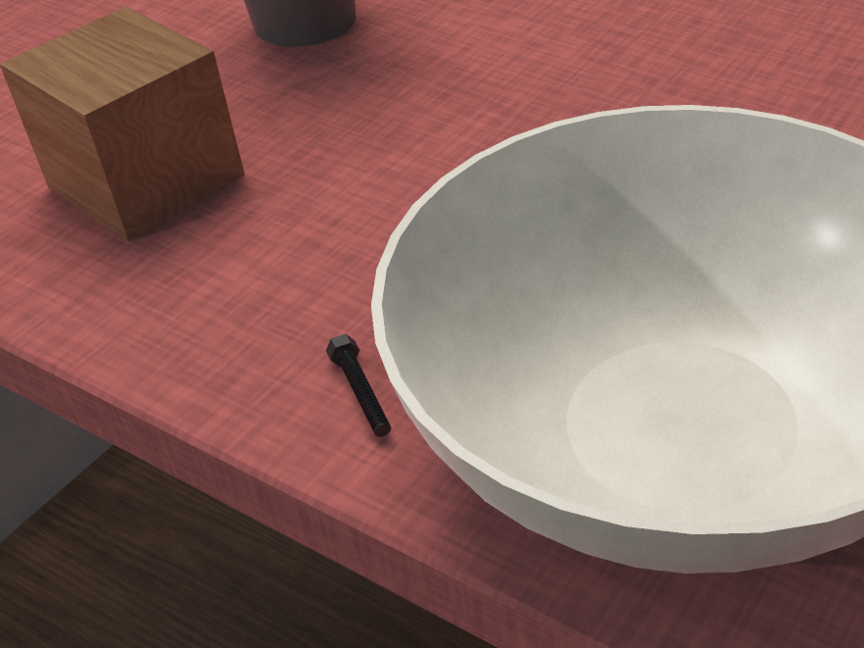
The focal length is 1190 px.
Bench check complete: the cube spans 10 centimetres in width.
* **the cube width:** 10 centimetres
